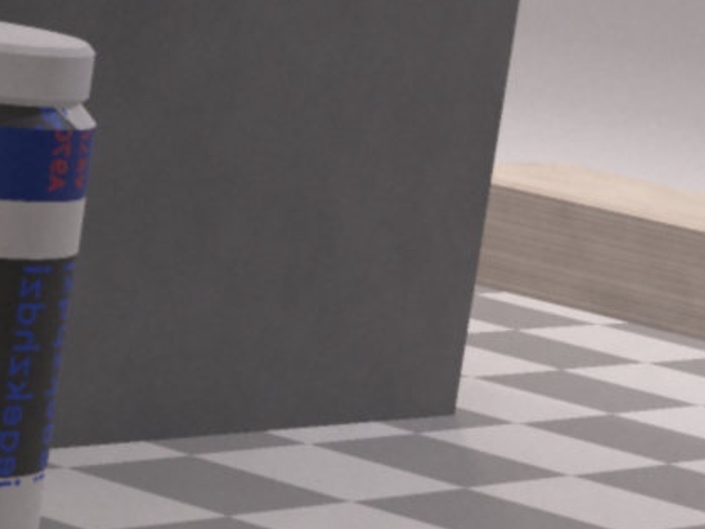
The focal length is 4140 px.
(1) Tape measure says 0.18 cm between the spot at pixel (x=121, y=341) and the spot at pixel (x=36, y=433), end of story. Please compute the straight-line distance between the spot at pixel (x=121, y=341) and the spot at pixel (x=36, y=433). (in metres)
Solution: I think there's been a mix-up: it looks like 0.185 m, not 0.18 cm.
